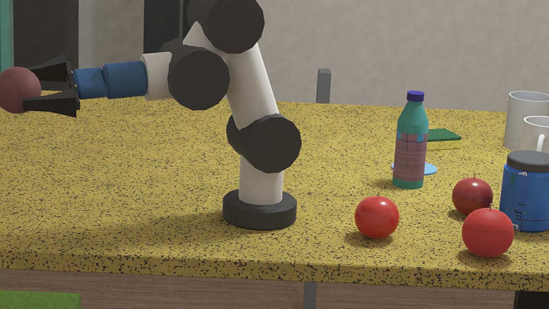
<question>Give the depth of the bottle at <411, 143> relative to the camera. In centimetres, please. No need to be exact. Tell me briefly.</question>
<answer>Relative to the camera, the bottle at <411, 143> sits at a depth of 193 cm.</answer>
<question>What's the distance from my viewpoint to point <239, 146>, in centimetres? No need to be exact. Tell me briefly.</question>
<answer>The z-distance from the camera to point <239, 146> is 171 cm.</answer>
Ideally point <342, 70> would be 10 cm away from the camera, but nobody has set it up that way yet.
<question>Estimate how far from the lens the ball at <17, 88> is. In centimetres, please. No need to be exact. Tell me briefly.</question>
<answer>The distance from the camera to the ball at <17, 88> is 154 cm.</answer>
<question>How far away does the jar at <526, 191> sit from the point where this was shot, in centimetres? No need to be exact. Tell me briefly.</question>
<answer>The jar at <526, 191> has a depth from the camera of 174 cm.</answer>
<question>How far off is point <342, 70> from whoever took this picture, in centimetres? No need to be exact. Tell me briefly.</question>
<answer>Seen from the camera, point <342, 70> lies at a depth of 490 cm.</answer>
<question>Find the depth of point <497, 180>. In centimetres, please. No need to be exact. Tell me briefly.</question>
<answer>The camera is separated from point <497, 180> by 203 cm.</answer>
